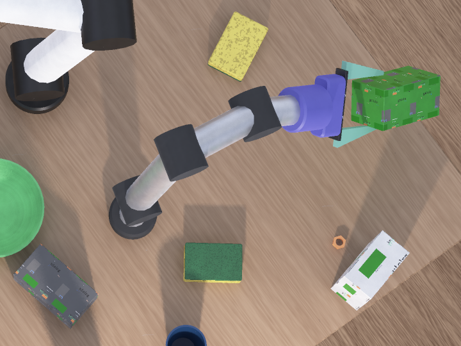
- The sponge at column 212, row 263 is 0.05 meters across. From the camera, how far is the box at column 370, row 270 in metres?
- The depth is 2.9 meters.
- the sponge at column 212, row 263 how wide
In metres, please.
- 0.05 meters
